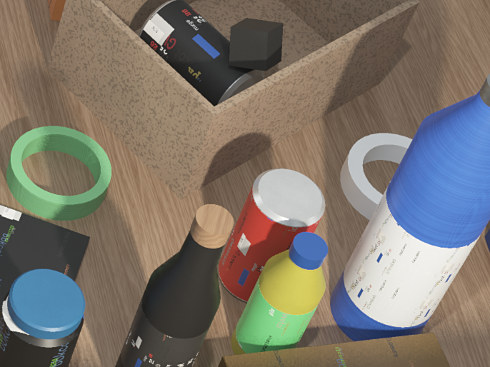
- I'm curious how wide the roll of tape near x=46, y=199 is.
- Approximately 0.1 m.
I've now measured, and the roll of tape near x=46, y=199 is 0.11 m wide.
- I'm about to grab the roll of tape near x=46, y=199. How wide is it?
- 0.11 m wide.
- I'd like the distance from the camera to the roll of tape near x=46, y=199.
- It's 1.77 m away.
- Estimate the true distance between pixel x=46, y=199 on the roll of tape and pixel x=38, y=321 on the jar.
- Straight line: 0.26 m.
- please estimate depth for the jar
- 1.54 m from the camera.
